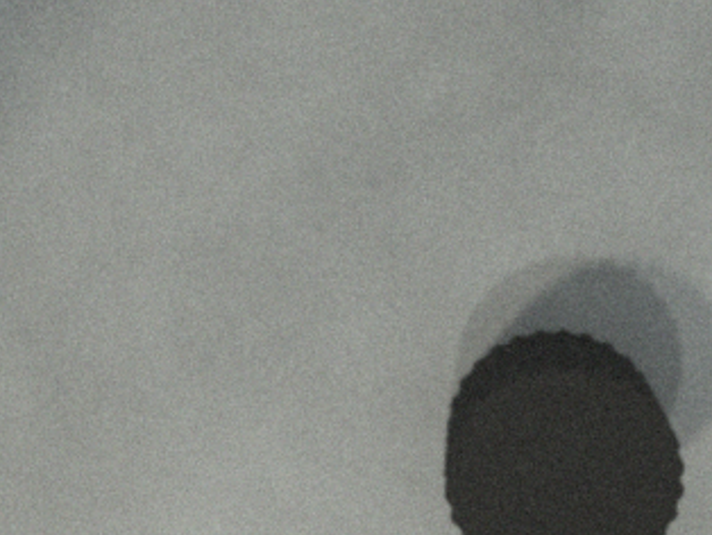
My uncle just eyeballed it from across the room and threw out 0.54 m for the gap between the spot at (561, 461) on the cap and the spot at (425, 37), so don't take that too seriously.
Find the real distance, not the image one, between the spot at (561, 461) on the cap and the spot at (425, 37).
About 0.102 m
